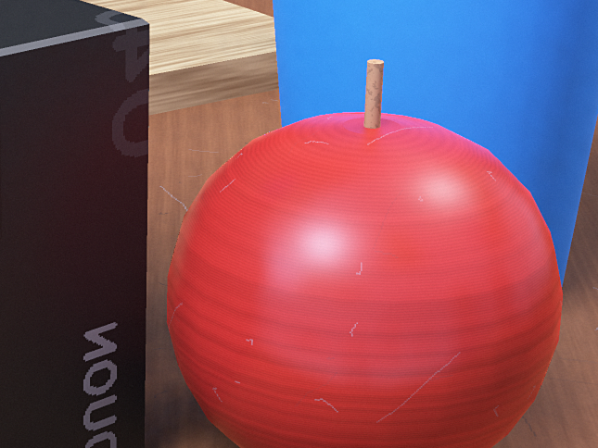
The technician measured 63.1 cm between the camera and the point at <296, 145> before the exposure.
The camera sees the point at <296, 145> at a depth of 63.1 cm.
